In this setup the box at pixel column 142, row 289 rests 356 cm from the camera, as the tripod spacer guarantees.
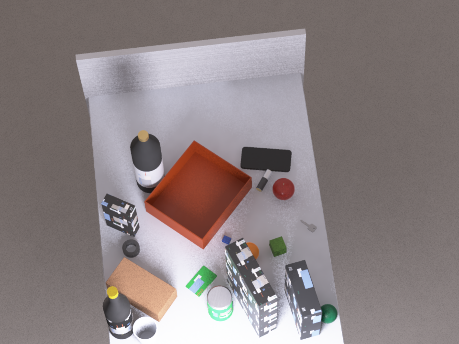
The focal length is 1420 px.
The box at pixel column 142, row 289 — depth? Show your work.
Depth: about 356.0 cm, as given
There's nothing to calculate: the depth is 356.0 cm.
